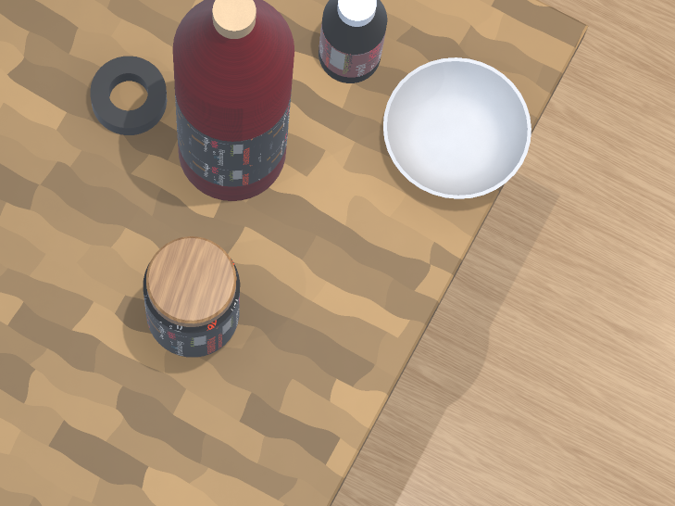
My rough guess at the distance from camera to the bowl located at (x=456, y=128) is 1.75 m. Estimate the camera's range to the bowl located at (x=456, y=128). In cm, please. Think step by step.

Real size: about 11.9 cm
Endpoints: (383, 128), (531, 128)
Size in the image = 531 - 383 = 148 px
Focal length: about 2420 px
Distance from the camera = focal length * real size / size in the image = 2420 * 11.9 / 148 = 194.6 cm
